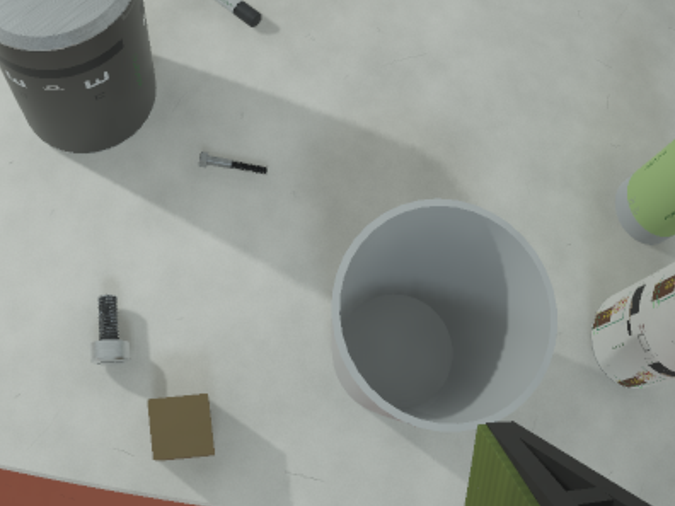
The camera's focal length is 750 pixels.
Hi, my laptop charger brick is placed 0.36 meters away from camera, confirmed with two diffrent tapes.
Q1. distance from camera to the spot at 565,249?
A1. 0.4 meters

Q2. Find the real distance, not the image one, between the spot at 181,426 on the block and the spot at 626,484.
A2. 0.233 meters

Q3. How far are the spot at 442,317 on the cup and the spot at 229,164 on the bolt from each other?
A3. 0.133 meters

